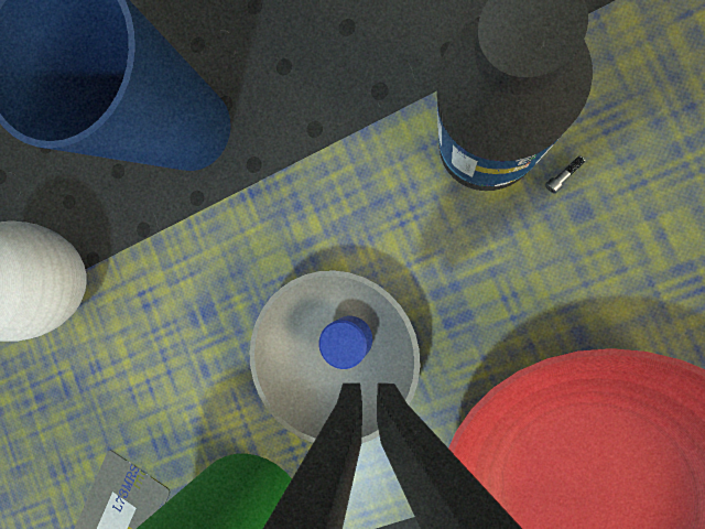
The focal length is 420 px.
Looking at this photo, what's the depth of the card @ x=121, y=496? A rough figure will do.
approximately 29 centimetres
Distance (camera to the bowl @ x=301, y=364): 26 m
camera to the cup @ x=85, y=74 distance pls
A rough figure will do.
approximately 23 centimetres
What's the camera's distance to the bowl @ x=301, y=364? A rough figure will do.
That 26 m doesn't fit this picture. I'd estimate 26 centimetres.
